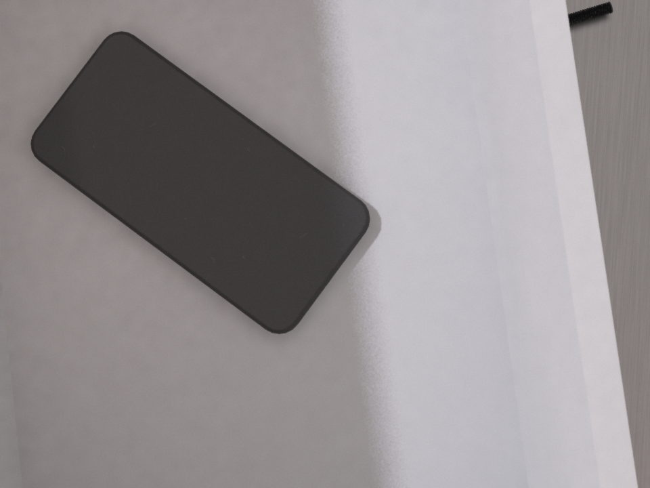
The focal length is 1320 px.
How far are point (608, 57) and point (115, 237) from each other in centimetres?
Approximately 25.4 centimeters.

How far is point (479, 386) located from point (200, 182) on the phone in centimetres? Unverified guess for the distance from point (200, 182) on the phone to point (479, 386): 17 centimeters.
Approximately 16.4 centimeters.

